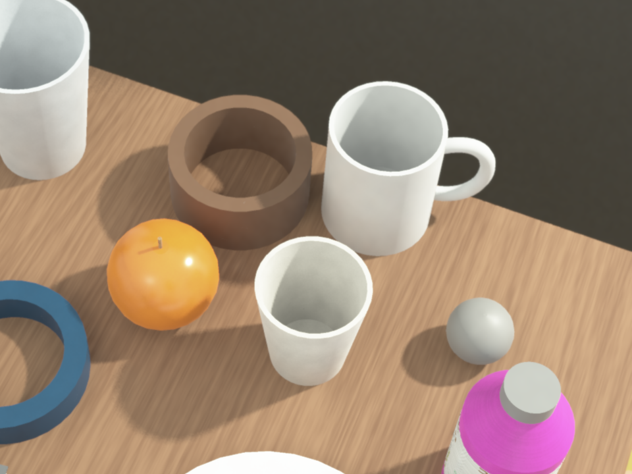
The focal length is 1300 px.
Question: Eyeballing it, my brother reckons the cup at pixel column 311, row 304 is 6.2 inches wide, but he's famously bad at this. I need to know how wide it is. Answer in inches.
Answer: 2.6 inches.

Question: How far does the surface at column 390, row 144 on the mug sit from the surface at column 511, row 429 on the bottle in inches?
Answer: 10.5 inches.

